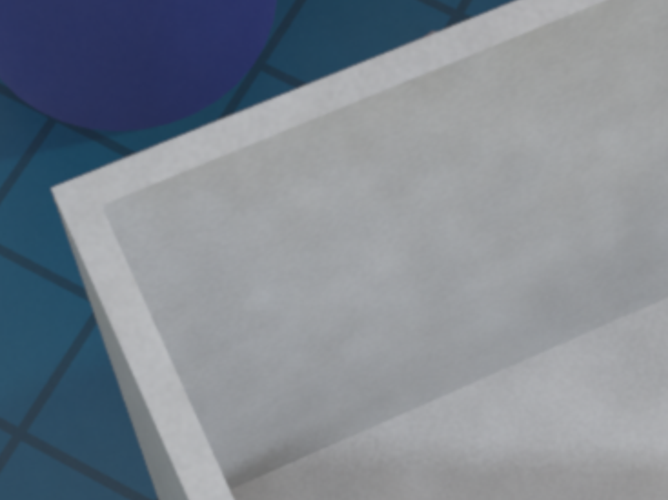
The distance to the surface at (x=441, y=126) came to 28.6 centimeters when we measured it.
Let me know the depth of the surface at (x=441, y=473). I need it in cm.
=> roughly 40.3 centimeters
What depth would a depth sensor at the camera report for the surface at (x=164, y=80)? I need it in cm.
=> roughly 41.7 centimeters
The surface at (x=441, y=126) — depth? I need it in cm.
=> 28.6 centimeters
